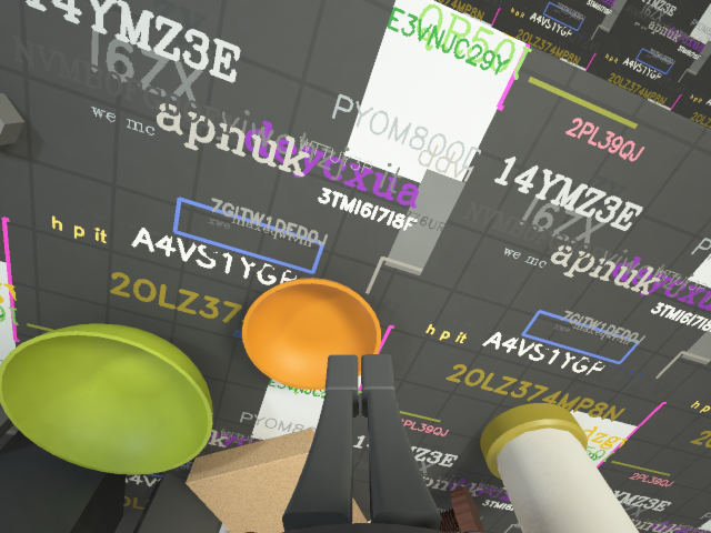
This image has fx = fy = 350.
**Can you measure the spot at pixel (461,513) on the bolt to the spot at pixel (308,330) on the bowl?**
Estimated: 9.5 inches.

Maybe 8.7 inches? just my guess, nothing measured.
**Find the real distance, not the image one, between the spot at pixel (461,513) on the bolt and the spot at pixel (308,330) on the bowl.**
Around 9.5 inches.

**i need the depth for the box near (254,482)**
The camera is 12.4 inches from the box near (254,482).

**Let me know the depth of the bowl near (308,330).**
That's 10.5 inches.

